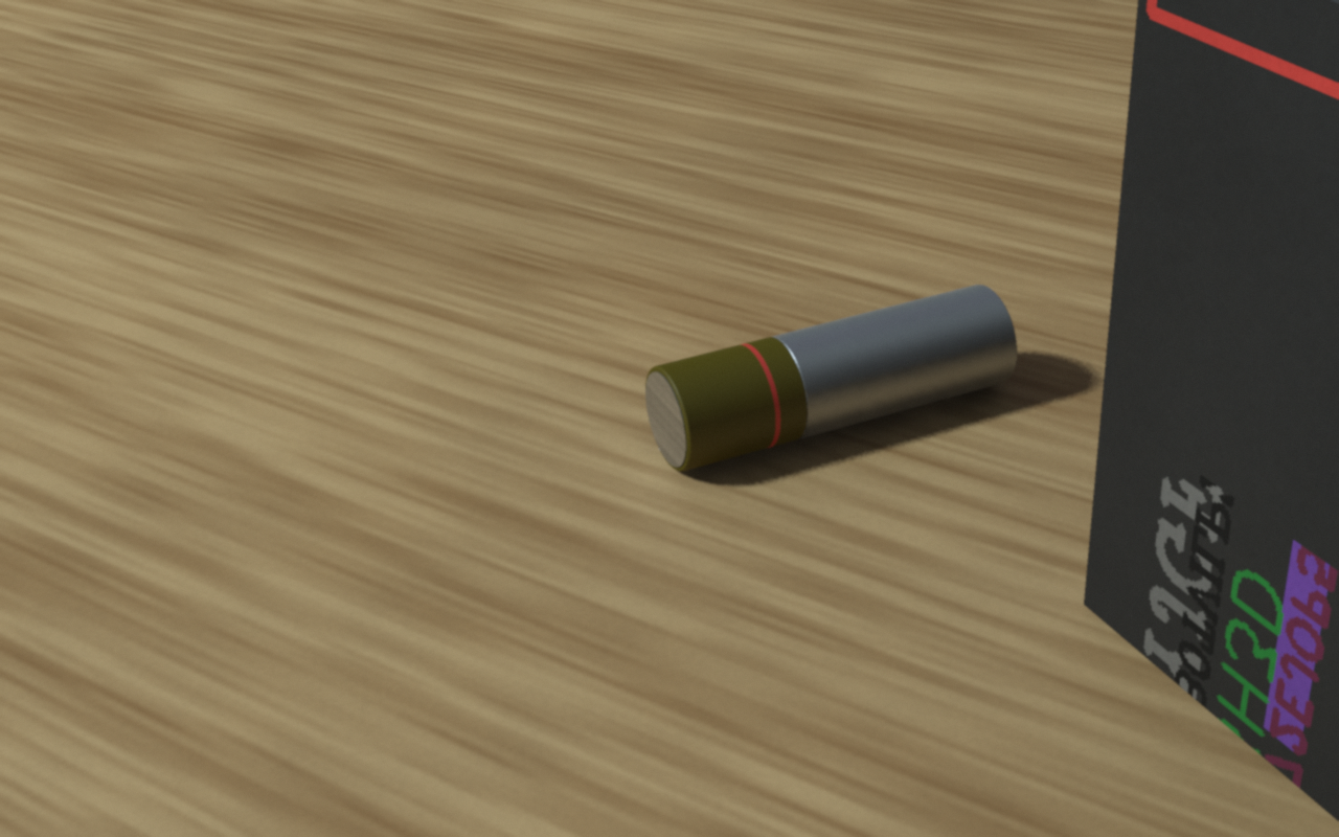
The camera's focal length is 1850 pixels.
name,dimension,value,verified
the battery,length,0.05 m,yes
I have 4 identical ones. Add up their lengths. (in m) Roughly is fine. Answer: Going by the figure you gave, it's 0.2 m.
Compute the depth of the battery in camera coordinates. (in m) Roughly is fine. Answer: That's 0.23 m.
